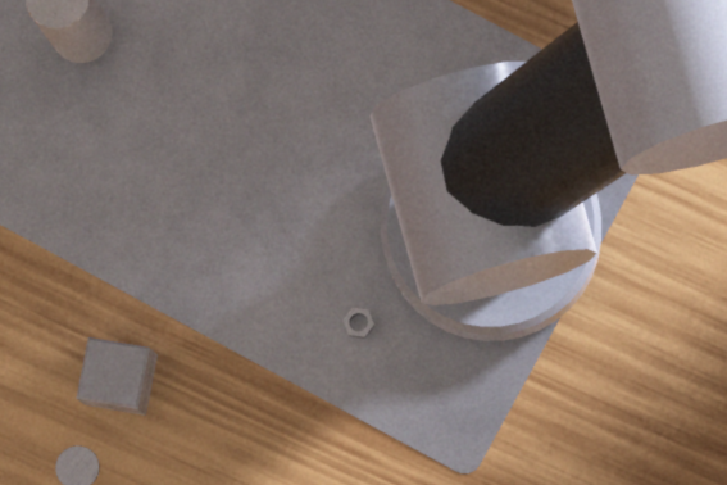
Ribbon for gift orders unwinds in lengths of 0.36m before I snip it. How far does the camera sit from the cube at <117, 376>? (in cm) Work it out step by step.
True size ≈ 4.0 cm
Edges: (83, 369), (152, 383)
Apparent size = √((152 - 83)² + (383 - 369)²) = 70 px
Focal length ≈ 3180 px
Depth = focal length · true size / apparent size = 3180 · 4.0 / 70 = 181.7 cm
